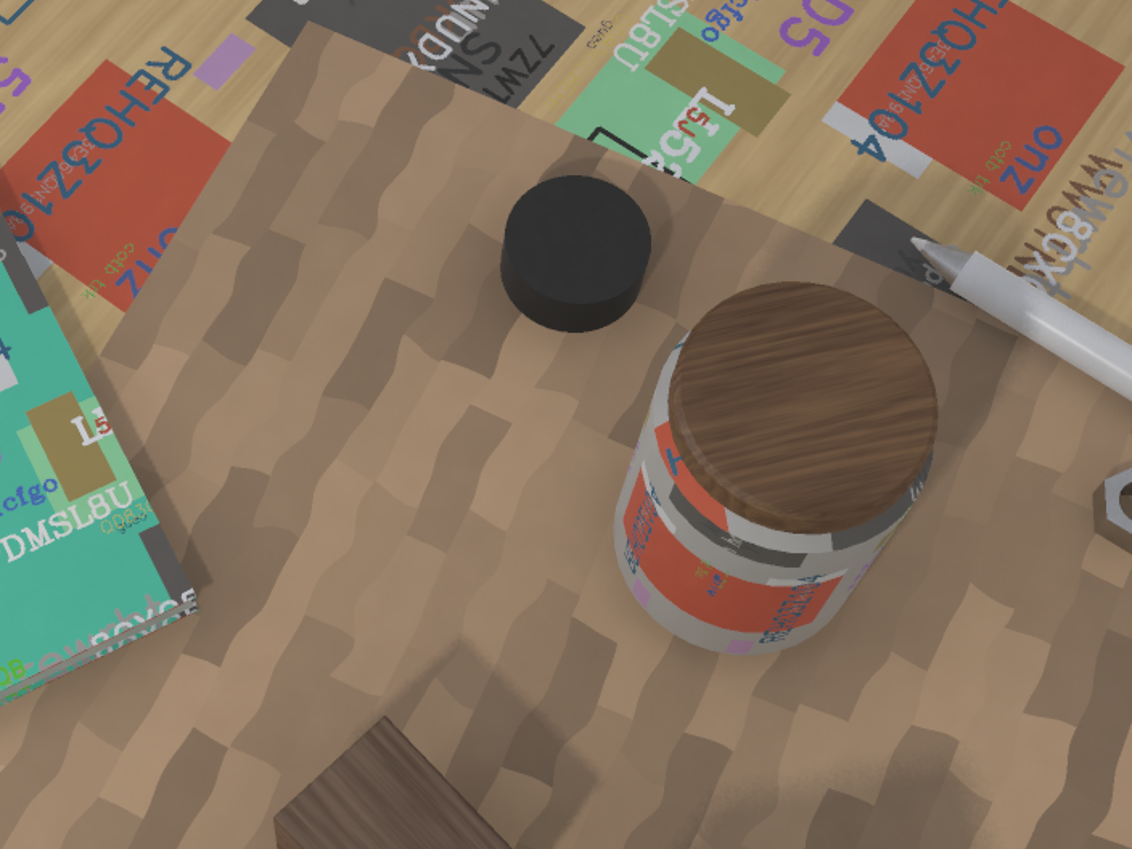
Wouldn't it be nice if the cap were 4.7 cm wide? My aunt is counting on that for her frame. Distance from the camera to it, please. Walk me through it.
True span ≈ 5.2 cm
Edges: (504, 242), (645, 265)
Span in pixels = √((645 - 504)² + (265 - 242)²) = 143 px
Focal length ≈ 2050 px
Distance = focal length · true span / span in pixels = 2050 · 5.2 / 143 = 74.5 cm
